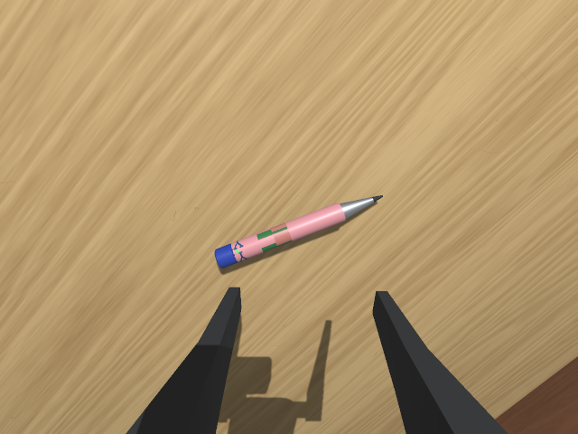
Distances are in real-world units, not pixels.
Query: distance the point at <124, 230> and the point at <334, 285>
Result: around 19.1 cm
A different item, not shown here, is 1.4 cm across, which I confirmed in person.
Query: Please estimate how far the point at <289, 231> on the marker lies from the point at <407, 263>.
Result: around 13.8 cm
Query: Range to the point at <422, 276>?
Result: around 29.8 cm
